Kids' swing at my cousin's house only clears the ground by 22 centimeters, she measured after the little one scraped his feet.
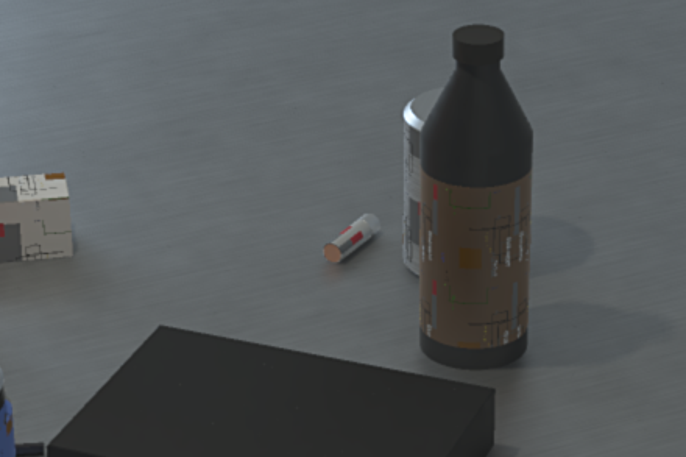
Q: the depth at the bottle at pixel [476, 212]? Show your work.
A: True span: about 21.0 cm
Endpoints: (476, 25), (476, 368)
Span in the image = 368 - 25 = 343 px
Focal length: about 2760 px
Distance = focal length * true span / span in the image = 2760 * 21.0 / 343 = 169.0 cm
